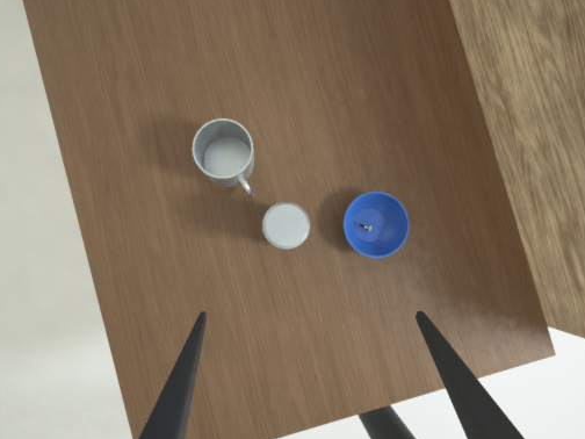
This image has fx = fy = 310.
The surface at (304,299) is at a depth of 55.2 cm.
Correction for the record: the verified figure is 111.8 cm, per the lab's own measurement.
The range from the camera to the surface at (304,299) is 111.8 cm.
